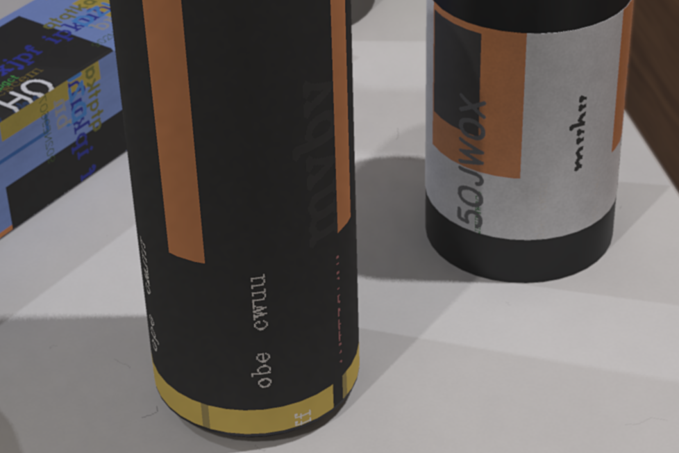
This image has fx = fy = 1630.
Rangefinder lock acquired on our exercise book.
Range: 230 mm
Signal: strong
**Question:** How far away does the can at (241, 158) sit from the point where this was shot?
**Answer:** 352 mm

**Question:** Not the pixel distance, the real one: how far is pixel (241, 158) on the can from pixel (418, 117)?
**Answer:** 181 mm

